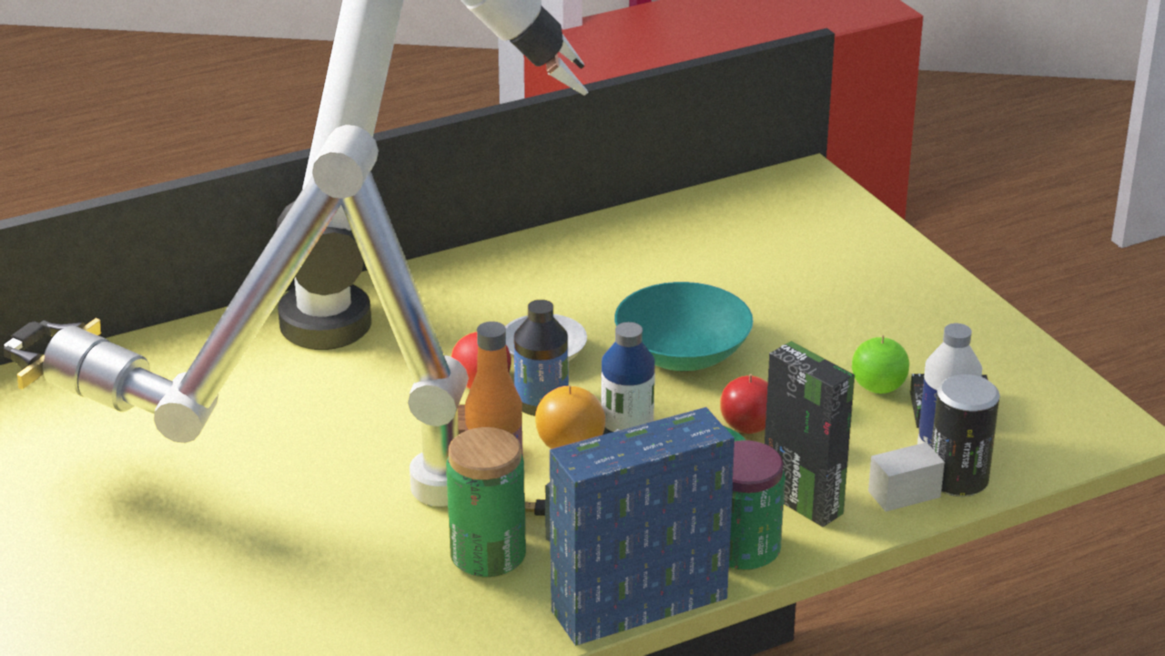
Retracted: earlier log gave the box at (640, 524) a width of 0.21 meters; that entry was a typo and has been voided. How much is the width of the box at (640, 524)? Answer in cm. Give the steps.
Distance from the camera ≈ 215.2 cm
Edge pixels: (550, 550), (730, 501)
Size in the image = √((730 - 550)² + (550 - 501)²) = 187 px
Focal length ≈ 2180 px
Physical size = distance from the camera × size in the image / focal length = 215.2 × 187 / 2180 = 18.5 cm
